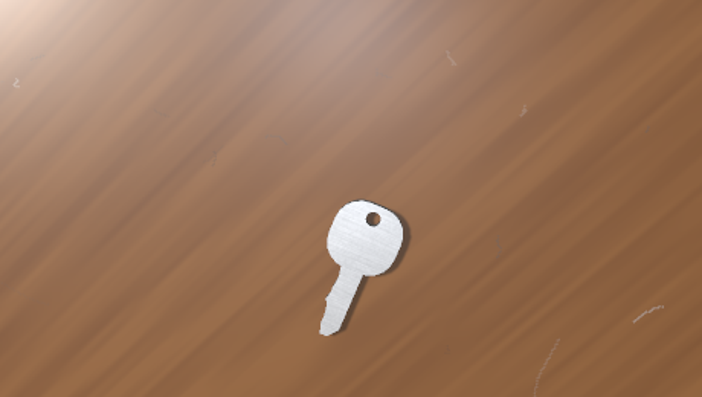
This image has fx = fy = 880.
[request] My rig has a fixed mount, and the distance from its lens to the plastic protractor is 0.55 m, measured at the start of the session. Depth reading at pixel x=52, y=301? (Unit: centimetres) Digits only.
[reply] 25.1
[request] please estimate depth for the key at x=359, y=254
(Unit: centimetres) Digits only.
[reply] 24
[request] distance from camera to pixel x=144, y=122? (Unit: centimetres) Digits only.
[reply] 24.3
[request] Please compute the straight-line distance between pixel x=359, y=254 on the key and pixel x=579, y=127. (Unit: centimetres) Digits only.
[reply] 6.6
